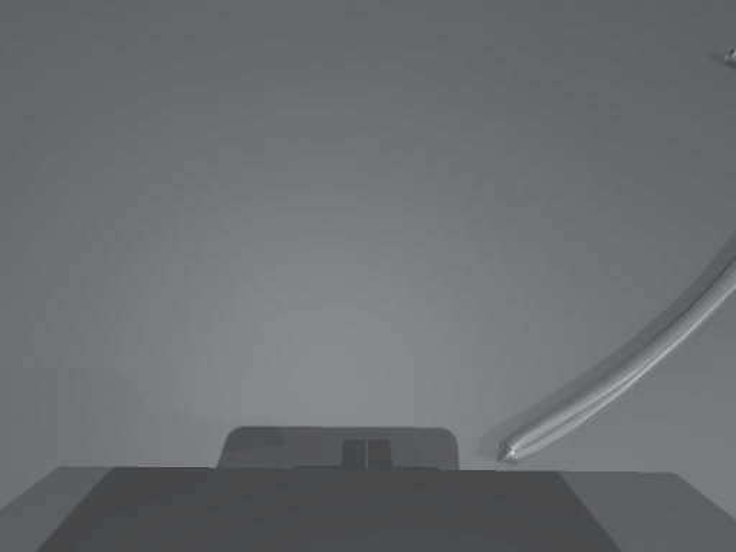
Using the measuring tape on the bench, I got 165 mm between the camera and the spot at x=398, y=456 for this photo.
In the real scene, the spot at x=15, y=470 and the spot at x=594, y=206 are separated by 282 mm, point to point.
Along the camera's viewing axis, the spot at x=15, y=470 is 152 mm out.
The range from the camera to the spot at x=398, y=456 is 165 mm.
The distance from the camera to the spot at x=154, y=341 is 172 mm.
